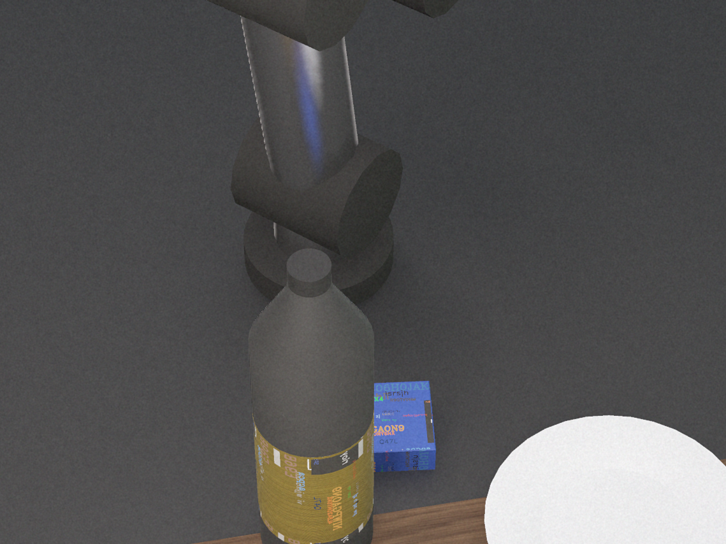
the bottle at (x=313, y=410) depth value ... 4.7 feet
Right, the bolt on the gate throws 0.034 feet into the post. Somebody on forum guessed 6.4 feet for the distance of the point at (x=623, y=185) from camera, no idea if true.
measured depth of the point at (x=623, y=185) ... 6.1 feet
